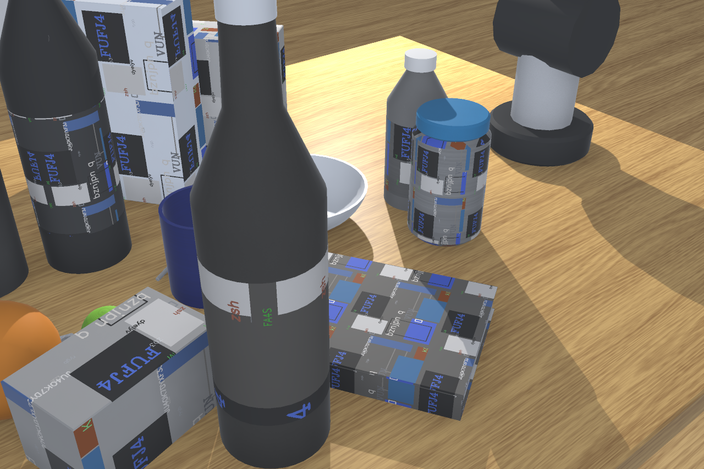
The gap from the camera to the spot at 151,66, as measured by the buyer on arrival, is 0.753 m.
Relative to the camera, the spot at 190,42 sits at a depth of 0.789 m.
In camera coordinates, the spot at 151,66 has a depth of 0.753 m.
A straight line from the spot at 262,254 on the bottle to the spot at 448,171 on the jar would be 0.33 m long.
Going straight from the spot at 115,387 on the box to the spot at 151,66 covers 0.377 m.
